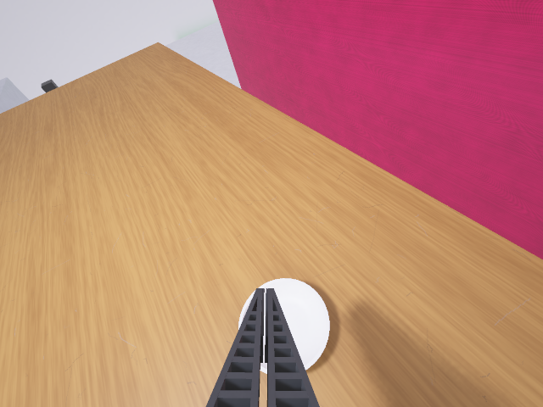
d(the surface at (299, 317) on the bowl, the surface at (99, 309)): 24.1 centimetres
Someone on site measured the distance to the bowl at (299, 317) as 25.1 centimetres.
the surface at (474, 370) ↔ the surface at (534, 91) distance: 44.1 centimetres
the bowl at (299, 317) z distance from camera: 25.1 centimetres
